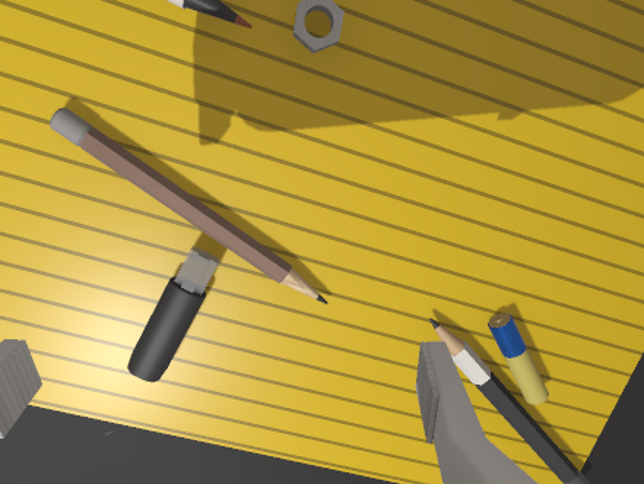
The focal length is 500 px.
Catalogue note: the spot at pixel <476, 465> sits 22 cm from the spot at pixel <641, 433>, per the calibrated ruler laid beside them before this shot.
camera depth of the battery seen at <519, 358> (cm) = 21.1
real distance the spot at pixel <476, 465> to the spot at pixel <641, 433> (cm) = 22
